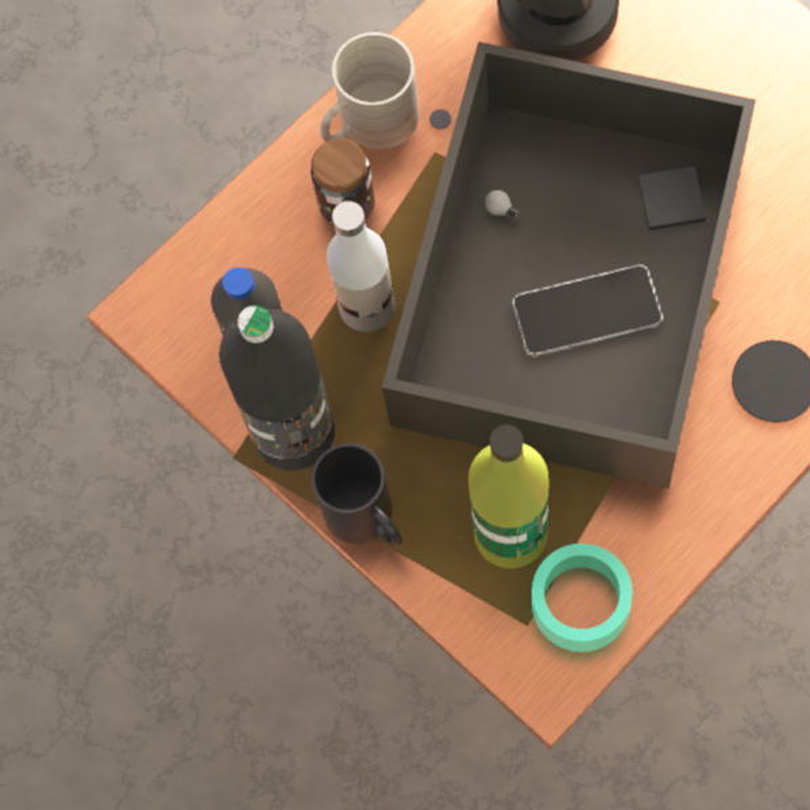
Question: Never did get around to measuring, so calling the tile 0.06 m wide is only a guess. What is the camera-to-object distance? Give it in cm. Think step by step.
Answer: Real span: about 6.0 cm
Endpoints: (645, 202), (699, 193)
Span in pixels = sqrt((699 - 645)^2 + (202 - 193)^2) = 55 px
Focal length: about 2060 px
Depth = focal length * real span / span in pixels = 2060 * 6.0 / 55 = 224.7 cm
